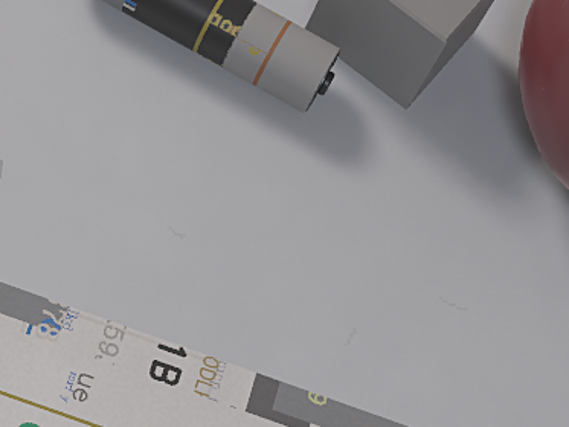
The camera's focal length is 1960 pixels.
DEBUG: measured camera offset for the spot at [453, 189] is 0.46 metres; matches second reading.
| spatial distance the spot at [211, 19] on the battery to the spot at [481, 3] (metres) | 0.061 |
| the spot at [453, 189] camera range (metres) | 0.46 |
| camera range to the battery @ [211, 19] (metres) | 0.446 |
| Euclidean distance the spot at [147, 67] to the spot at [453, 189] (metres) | 0.077 |
